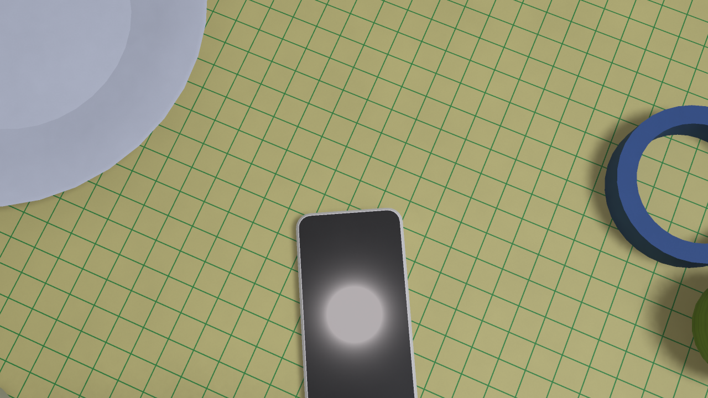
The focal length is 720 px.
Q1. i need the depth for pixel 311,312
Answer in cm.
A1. That's 44.8 cm.

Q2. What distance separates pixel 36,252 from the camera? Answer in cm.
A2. About 46.7 cm.

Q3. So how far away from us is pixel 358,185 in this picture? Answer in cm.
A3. Somewhere near 47.2 cm.

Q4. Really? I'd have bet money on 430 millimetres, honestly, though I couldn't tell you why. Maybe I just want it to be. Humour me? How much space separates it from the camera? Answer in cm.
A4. Approximately 47.2 cm.

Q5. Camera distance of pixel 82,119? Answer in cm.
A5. Looks like 47.8 cm.

